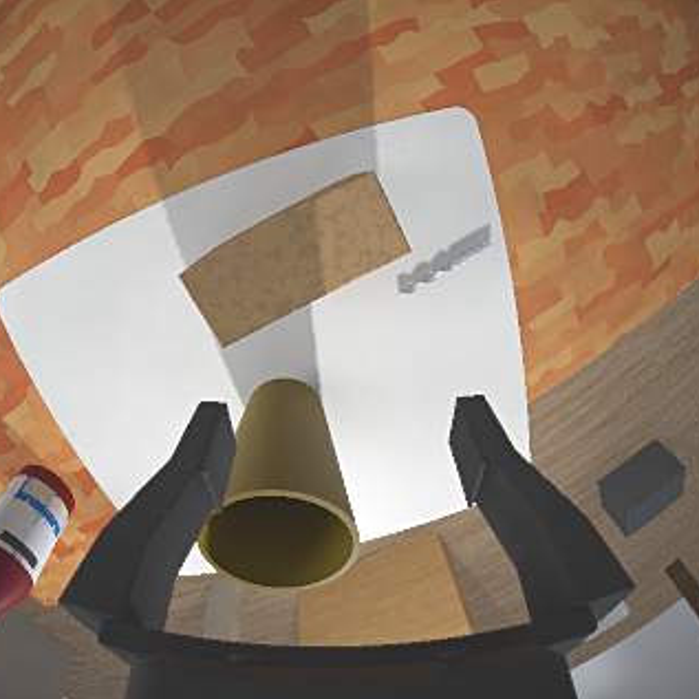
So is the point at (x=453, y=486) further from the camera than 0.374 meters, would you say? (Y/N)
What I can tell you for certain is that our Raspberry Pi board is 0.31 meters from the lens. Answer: N.
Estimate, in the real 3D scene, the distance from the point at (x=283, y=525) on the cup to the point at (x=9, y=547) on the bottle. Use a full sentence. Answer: As the crow flies, the point at (x=283, y=525) on the cup to the point at (x=9, y=547) on the bottle is 0.194 meters.
